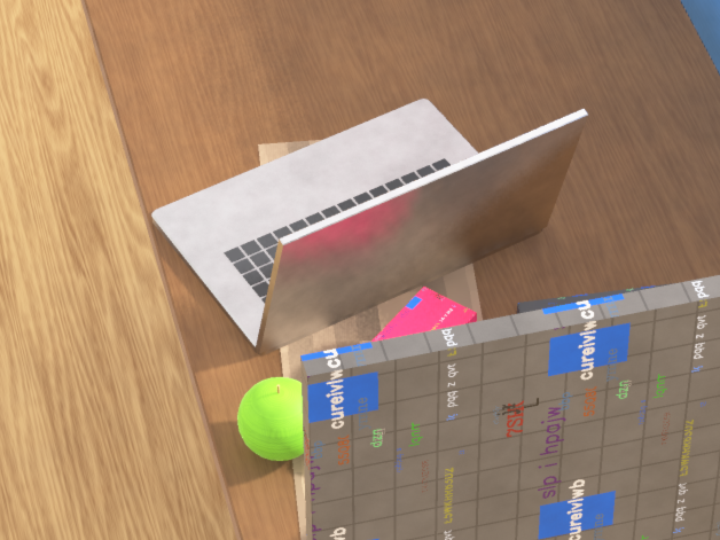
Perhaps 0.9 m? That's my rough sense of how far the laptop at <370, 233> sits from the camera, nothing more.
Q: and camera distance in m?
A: The laptop at <370, 233> sits about 2.64 m away.
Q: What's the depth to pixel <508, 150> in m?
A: Maybe 2.65 m.
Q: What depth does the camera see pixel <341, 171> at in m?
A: 2.91 m or so.
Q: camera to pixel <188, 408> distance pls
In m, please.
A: Approximately 3.79 m.
